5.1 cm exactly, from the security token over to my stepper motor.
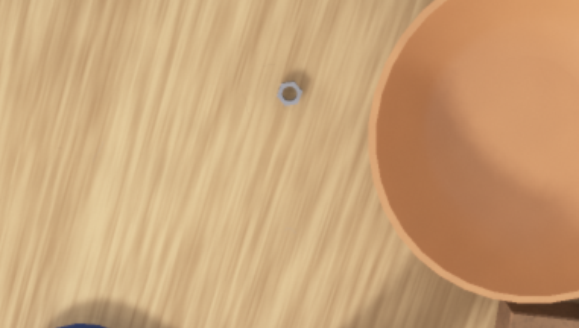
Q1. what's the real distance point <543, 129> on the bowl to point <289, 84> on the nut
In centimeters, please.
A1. 11.2

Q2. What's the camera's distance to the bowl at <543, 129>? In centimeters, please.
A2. 42

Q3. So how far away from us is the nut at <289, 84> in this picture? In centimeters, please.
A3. 41.6

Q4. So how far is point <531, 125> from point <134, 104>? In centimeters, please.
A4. 17.3

